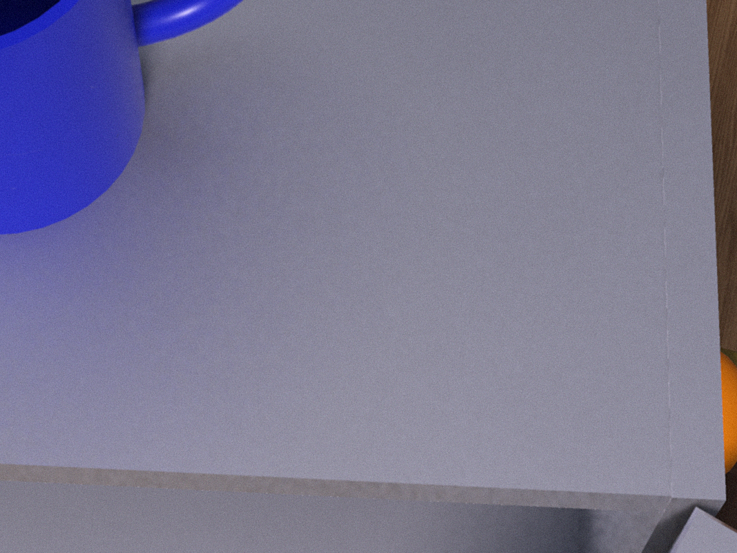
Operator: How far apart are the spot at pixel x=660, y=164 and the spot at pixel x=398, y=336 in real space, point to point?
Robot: 7.9 centimetres
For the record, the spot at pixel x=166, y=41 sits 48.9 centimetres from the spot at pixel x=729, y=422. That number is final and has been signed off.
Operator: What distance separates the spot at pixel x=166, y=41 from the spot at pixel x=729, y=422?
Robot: 48.9 centimetres
